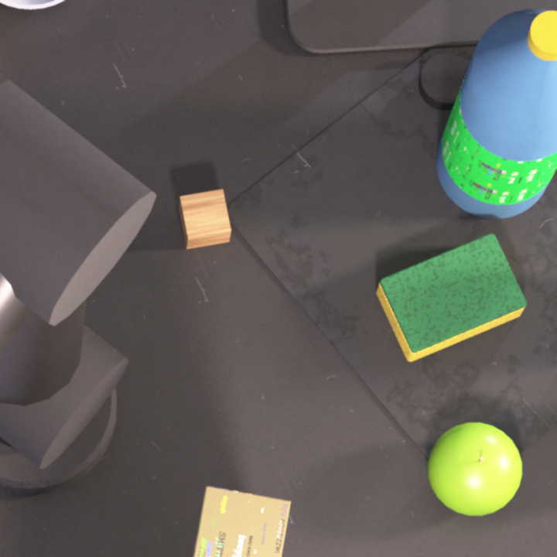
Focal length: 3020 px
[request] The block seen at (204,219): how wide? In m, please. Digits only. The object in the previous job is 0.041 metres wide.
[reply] 0.04
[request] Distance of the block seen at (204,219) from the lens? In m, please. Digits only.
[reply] 2.27
